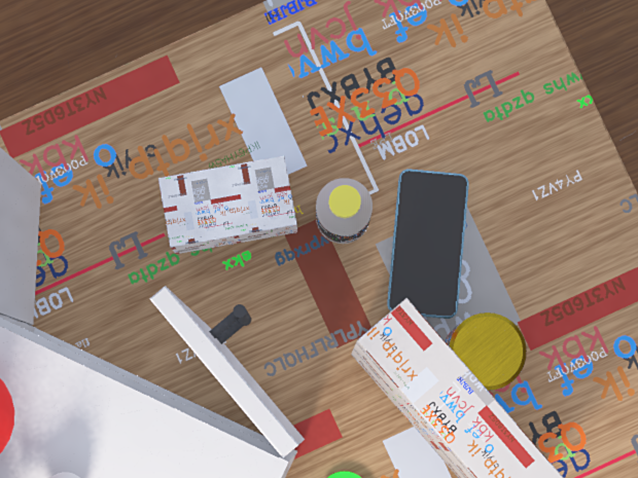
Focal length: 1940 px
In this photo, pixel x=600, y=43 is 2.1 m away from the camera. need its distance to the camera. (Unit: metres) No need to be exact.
2.1

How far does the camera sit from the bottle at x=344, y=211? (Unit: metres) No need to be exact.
1.4

